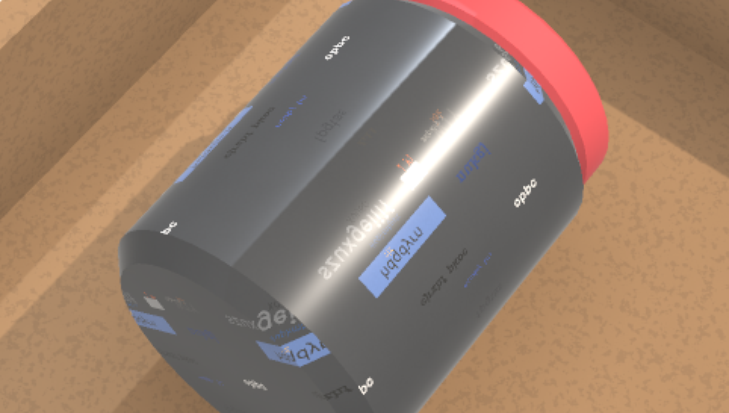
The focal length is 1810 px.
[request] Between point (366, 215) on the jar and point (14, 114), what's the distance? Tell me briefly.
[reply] Just about 12.2 cm.
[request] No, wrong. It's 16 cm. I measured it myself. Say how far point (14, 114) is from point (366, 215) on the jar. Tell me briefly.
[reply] It comes to 16 cm.
